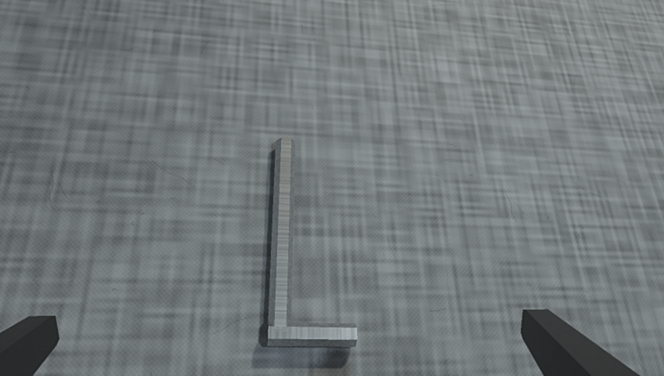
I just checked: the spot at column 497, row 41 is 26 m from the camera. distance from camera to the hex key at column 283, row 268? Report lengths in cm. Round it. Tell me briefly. 18 cm from the camera.
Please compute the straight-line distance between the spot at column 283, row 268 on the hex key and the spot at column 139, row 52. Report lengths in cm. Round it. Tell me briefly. 12 cm
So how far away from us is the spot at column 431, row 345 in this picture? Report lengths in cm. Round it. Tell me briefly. Roughly 19 cm.
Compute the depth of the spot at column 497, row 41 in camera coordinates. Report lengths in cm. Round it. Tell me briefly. I think there's been a mix-up: it looks like 26 cm, not 26 m.
